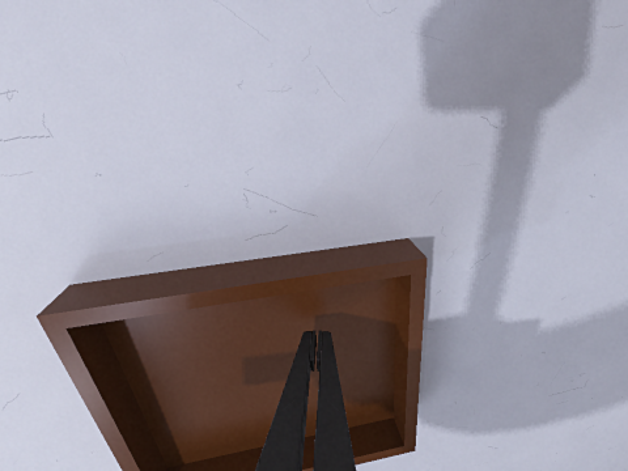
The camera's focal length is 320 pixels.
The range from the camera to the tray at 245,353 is 158 mm.
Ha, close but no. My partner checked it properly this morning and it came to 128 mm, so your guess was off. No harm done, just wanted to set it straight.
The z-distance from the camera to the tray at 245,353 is 128 mm.
